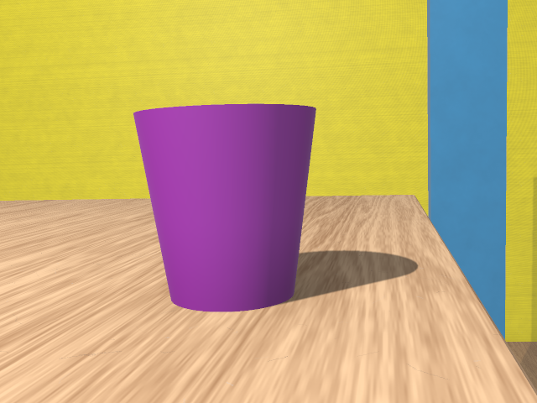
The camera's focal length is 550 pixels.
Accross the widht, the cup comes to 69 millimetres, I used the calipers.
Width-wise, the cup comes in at 69 millimetres.
